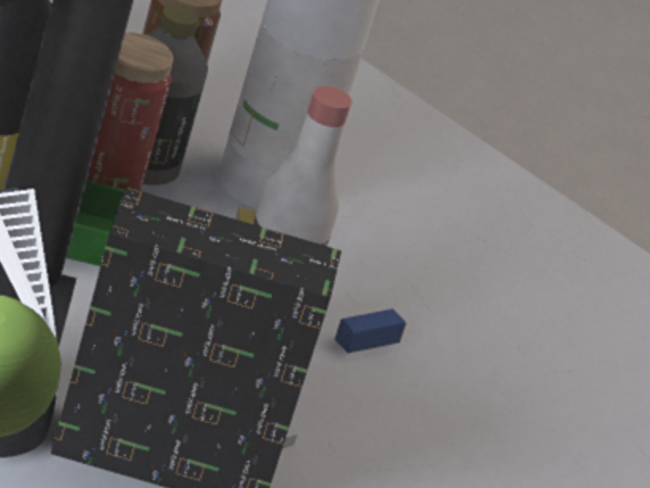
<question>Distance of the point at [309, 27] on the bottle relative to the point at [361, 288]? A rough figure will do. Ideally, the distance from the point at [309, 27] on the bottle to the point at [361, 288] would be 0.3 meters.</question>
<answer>They're about 0.2 meters apart.</answer>
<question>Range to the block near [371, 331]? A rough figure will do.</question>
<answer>Close to 2.4 meters.</answer>
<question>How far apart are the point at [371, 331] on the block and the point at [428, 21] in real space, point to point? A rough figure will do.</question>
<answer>It comes to 2 meters.</answer>
